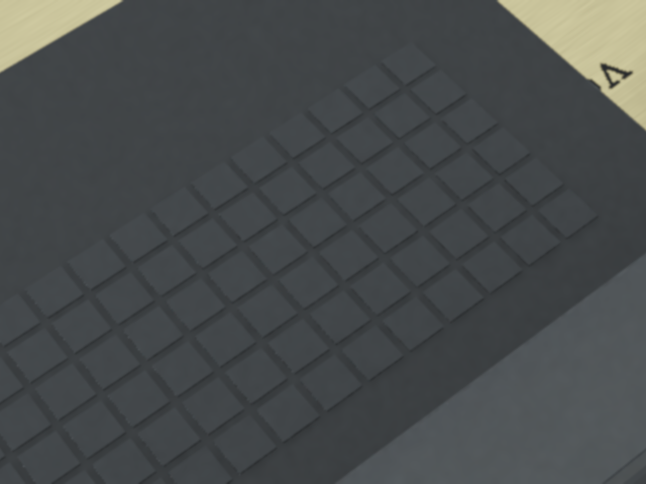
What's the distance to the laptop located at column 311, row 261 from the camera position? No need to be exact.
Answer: 55 cm
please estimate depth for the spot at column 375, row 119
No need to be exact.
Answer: 59 cm
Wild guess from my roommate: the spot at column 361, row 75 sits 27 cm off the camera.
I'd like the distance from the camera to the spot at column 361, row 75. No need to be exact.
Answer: 60 cm
